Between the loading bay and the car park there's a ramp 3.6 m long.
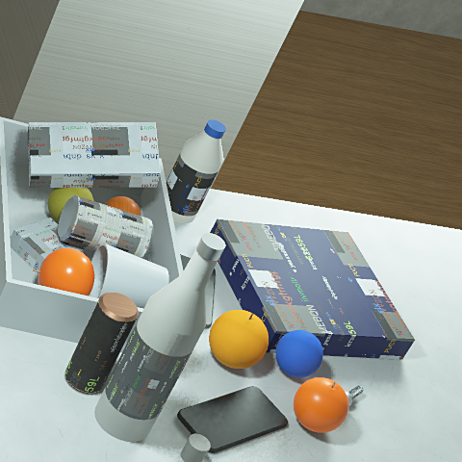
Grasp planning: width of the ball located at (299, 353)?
0.07 m
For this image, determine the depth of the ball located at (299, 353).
2.08 m
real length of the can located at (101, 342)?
0.14 m
